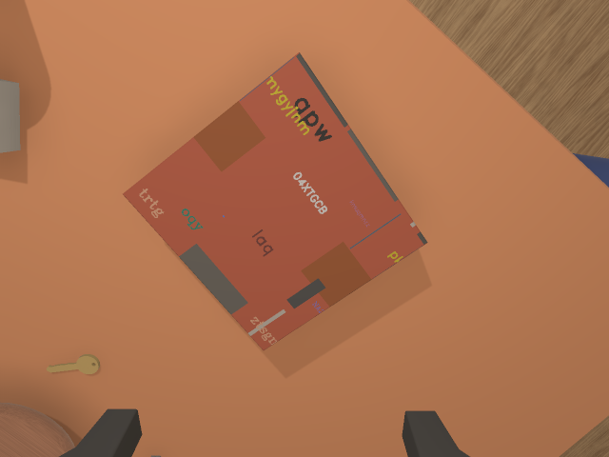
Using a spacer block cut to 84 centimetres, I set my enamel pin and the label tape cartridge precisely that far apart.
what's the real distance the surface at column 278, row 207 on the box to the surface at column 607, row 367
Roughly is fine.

approximately 38 centimetres

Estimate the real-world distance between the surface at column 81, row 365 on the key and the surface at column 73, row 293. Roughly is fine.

approximately 8 centimetres

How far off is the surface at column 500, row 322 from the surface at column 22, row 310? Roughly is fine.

approximately 46 centimetres

